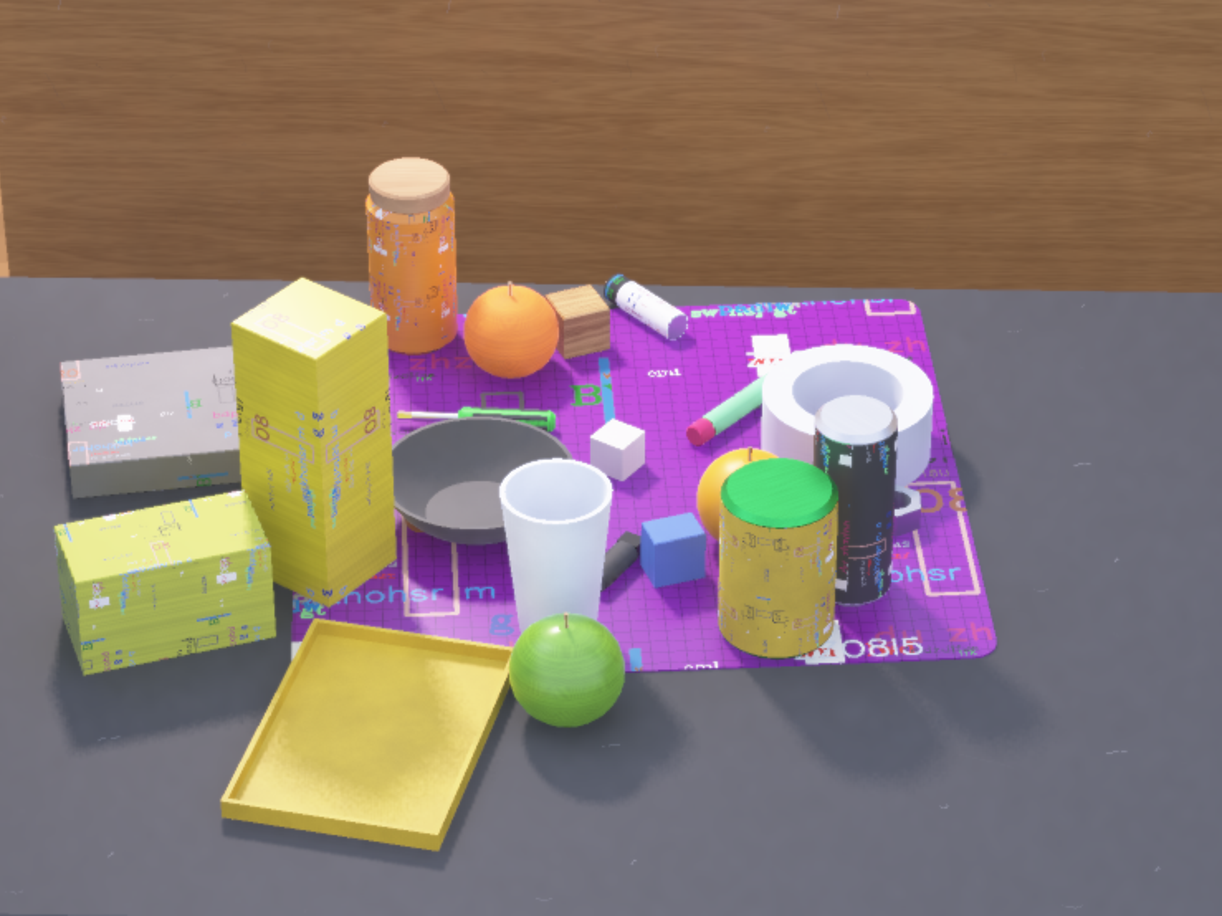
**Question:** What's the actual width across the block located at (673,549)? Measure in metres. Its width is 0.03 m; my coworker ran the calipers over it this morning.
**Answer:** 0.03

